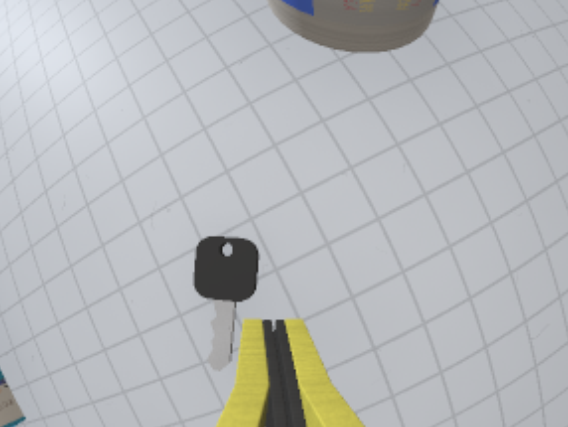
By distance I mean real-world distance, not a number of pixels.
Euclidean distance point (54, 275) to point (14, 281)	0.025 m
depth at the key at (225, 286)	0.096 m
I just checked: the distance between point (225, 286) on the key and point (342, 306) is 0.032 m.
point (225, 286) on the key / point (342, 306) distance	0.032 m
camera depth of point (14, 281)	0.101 m
